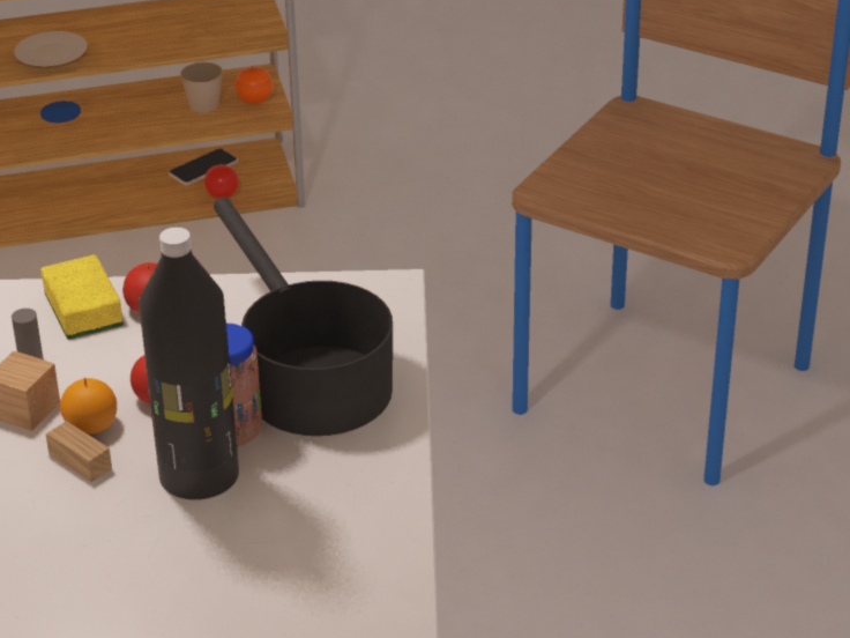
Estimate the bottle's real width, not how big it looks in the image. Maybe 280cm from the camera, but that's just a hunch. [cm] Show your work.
Depth ≈ 211.4 cm
Endpoints: (145, 368), (229, 358)
Span in pixels = √((229 - 145)² + (368 - 358)²) = 85 px
Focal length ≈ 2040 px
Actual span = depth × span in pixels / focal length = 211.4 × 85 / 2040 = 8.8 cm
